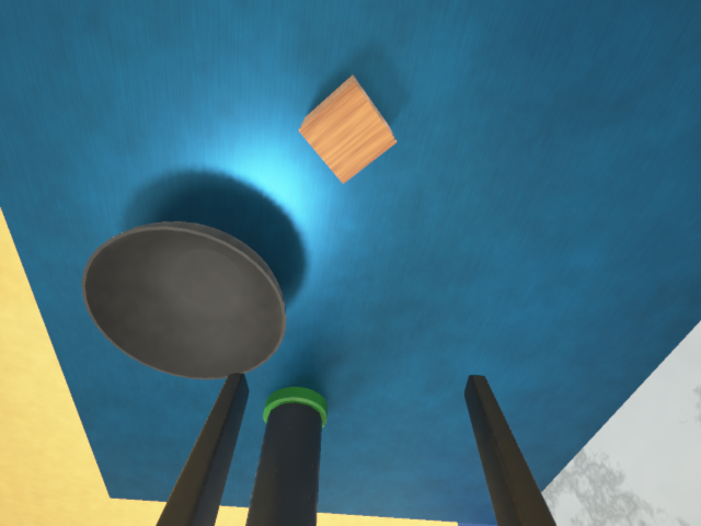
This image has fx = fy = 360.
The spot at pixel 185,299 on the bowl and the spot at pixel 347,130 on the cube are 27 cm apart.
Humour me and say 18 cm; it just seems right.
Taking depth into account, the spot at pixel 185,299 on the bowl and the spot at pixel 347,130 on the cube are 27 cm apart.
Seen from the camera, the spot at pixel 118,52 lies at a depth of 27.8 cm.
